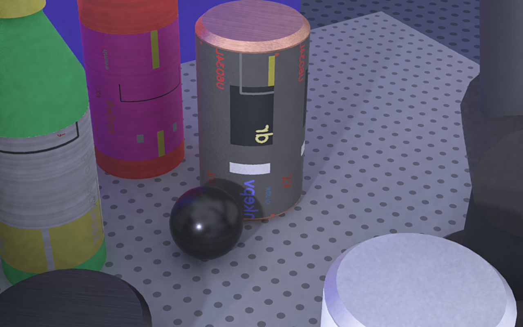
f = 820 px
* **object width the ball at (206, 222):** 4.1 cm
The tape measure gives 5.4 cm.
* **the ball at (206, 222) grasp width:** 5.4 cm
